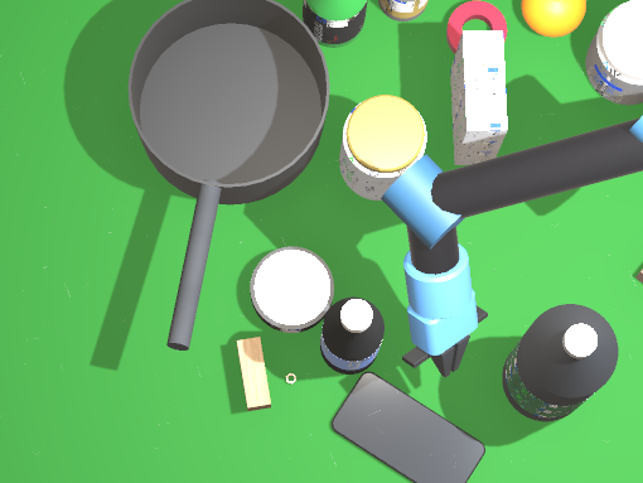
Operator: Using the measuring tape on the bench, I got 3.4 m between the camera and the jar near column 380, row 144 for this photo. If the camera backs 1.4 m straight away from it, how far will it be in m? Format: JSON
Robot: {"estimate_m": 4.8}
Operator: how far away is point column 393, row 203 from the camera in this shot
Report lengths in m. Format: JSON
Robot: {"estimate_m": 3.2}
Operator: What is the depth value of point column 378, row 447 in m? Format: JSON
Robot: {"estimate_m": 3.5}
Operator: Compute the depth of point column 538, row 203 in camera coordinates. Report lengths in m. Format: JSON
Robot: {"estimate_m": 3.6}
